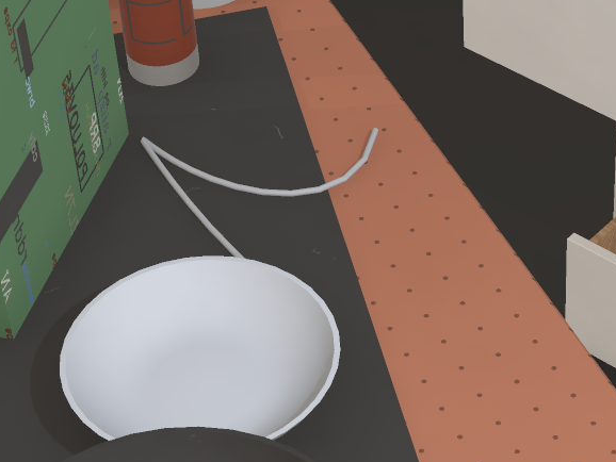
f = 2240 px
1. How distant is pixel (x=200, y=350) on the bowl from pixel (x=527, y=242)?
around 139.9 centimetres
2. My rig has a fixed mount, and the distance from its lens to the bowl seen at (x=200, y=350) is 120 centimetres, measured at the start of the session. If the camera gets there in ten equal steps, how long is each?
12 centimetres
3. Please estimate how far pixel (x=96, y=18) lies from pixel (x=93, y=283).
around 15 centimetres
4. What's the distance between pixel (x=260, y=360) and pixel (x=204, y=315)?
around 4.4 centimetres
